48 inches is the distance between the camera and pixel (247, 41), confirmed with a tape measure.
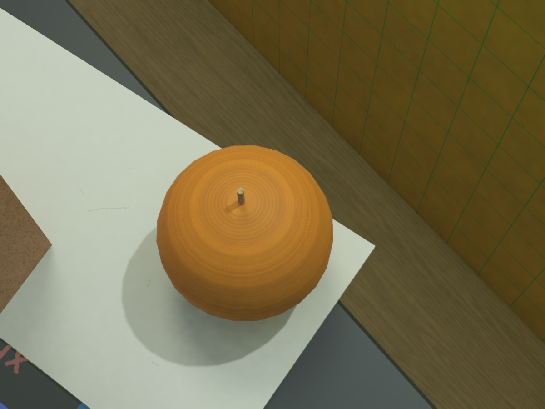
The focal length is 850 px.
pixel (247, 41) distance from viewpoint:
48 inches
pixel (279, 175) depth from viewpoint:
12.5 inches
